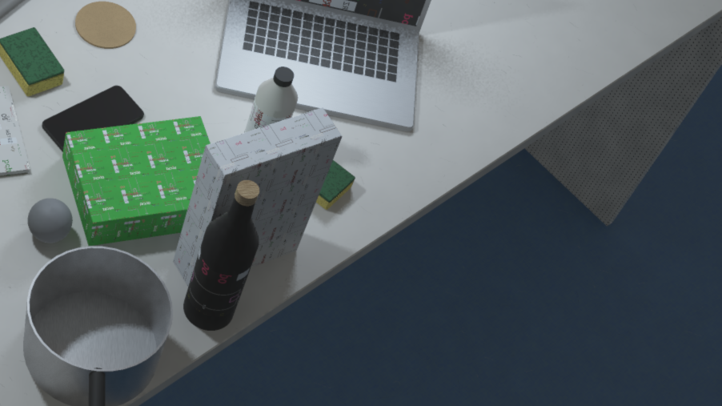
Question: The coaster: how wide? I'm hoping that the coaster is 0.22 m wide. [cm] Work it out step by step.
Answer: Distance from the camera ≈ 249.3 cm
Edges: (75, 24), (135, 24)
Span in pixels = 135 - 75 = 60 px
Focal length ≈ 1510 px
Physical span = distance from the camera · span in pixels / focal length = 249.3 · 60 / 1510 = 9.9 cm
